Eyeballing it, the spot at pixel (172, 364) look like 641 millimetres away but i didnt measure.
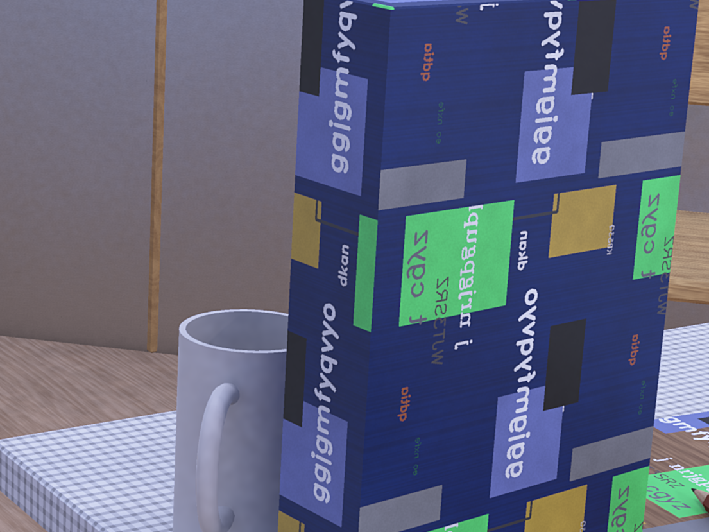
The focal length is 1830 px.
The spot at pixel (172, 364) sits 3390 millimetres from the camera.
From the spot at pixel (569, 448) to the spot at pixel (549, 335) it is 60 millimetres.
